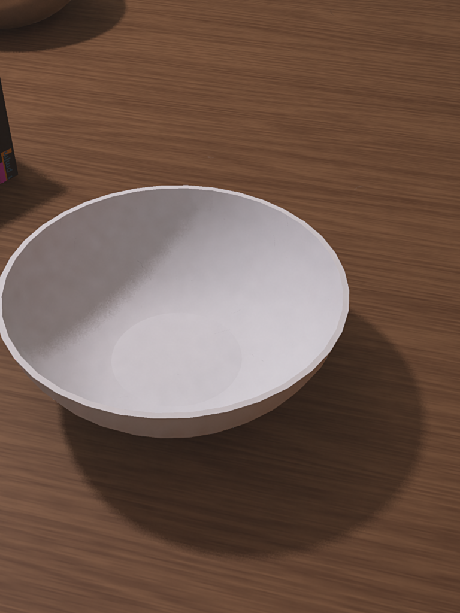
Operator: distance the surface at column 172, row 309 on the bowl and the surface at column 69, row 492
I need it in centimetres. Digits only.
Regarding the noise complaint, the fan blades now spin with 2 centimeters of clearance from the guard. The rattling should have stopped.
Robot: 12.9
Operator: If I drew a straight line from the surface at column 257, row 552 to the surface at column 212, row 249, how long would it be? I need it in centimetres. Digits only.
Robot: 18.5
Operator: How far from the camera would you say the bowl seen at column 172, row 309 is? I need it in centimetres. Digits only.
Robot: 46.7
